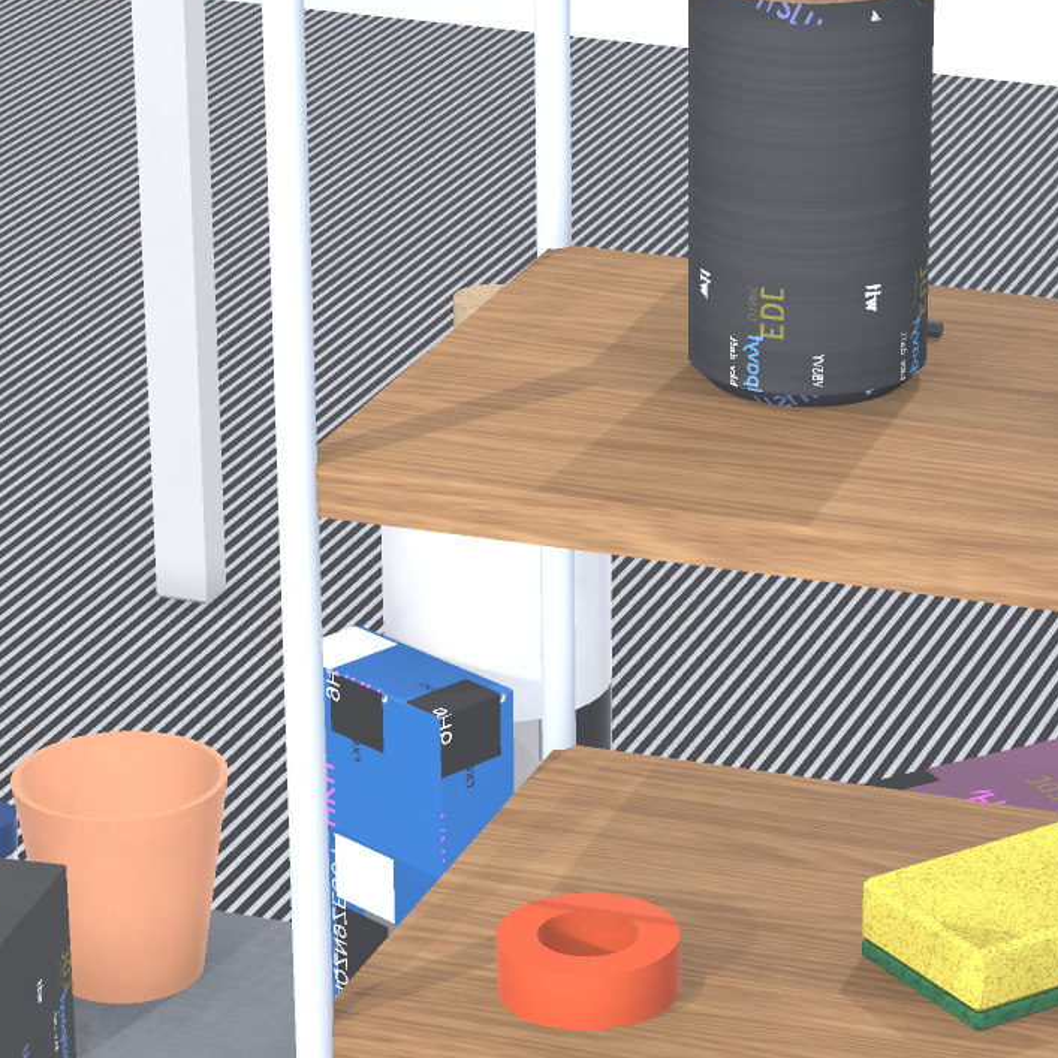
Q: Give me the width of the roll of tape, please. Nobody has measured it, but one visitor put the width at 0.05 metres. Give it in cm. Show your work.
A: Distance from the camera ≈ 143.9 cm
Edges: (497, 962), (680, 962)
Span in pixels = 680 - 497 = 183 px
Focal length ≈ 4630 px
Real span = distance from the camera · span in pixels / focal length = 143.9 · 183 / 4630 = 5.7 cm
